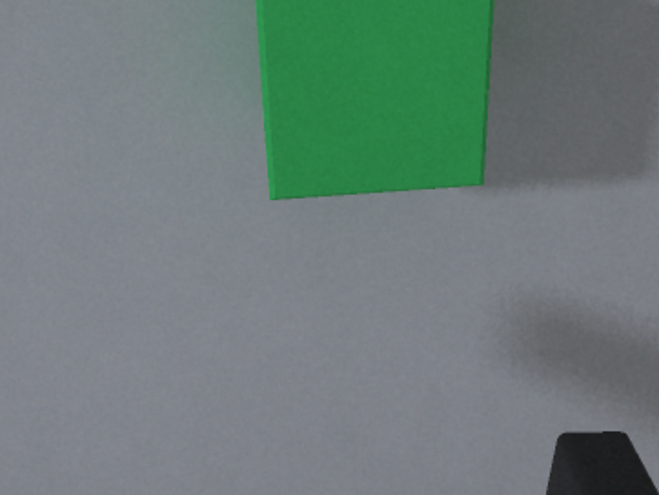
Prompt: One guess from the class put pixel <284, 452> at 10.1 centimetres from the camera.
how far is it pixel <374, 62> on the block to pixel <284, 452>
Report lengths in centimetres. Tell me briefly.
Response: The distance from pixel <374, 62> on the block to pixel <284, 452> is 13.8 centimetres.

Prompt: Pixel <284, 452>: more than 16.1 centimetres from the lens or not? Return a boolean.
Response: true

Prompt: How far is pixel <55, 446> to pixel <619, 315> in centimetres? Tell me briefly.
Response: Measured in 3D, the distance from pixel <55, 446> to pixel <619, 315> is 15.9 centimetres.

